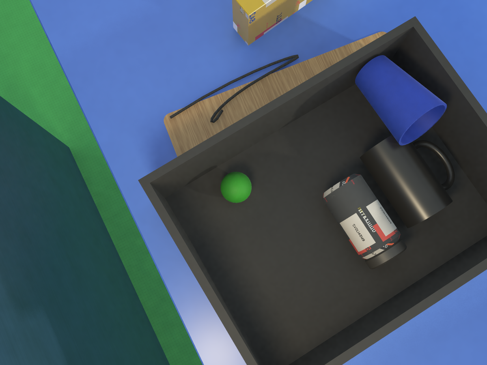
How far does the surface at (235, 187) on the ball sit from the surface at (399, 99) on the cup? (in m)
0.233
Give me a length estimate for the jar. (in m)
0.117
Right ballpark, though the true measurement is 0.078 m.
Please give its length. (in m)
0.078
